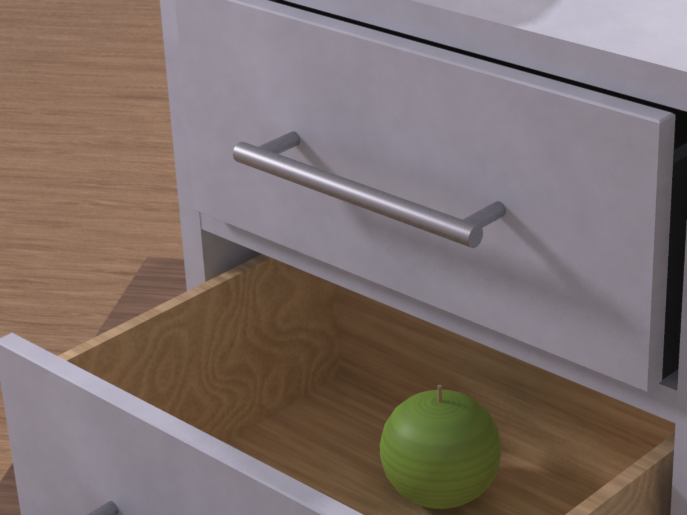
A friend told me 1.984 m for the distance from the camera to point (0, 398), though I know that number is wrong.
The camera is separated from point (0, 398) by 2.762 m.
